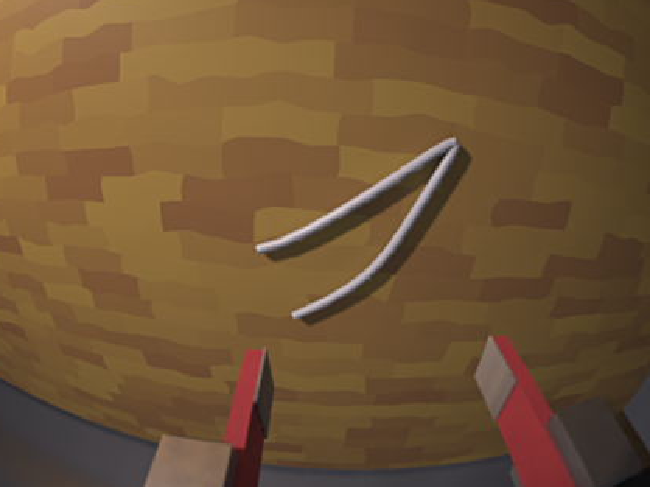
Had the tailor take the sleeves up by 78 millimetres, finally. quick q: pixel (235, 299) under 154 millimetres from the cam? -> No.
